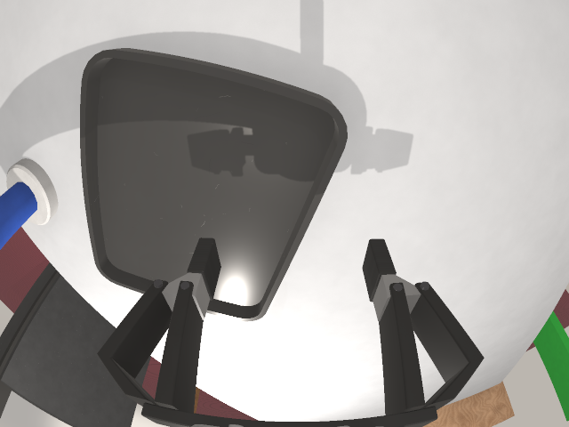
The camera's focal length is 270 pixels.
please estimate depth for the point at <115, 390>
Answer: 1.127 metres
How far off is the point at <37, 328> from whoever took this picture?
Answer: 0.85 metres
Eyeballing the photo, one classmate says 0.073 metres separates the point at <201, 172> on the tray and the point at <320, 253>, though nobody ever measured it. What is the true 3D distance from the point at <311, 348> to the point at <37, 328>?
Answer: 1.341 metres
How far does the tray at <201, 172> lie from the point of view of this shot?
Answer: 0.239 metres
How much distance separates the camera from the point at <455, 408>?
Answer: 0.749 metres
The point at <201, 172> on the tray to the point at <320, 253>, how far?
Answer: 0.152 metres
